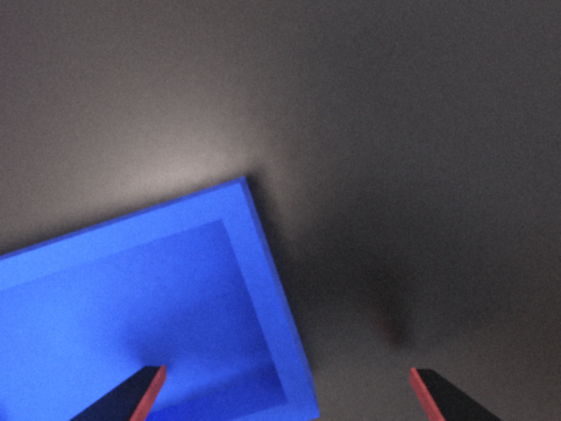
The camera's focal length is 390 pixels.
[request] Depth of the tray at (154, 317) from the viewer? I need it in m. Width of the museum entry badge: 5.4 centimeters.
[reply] 0.103m
